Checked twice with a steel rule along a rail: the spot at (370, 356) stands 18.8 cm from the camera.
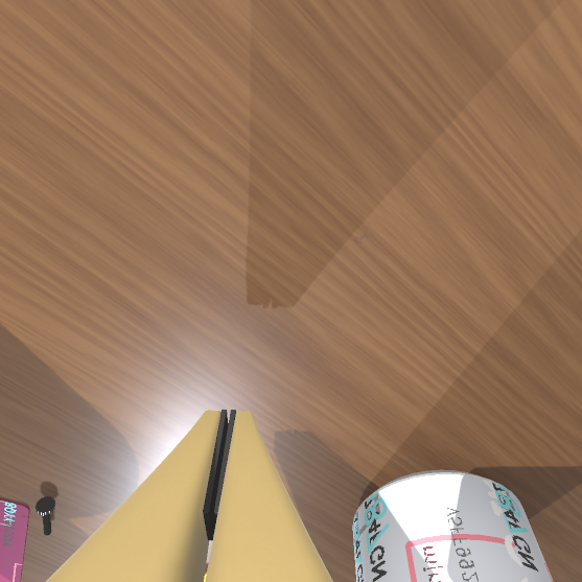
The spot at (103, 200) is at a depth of 15.7 cm.
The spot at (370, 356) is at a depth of 18.8 cm.
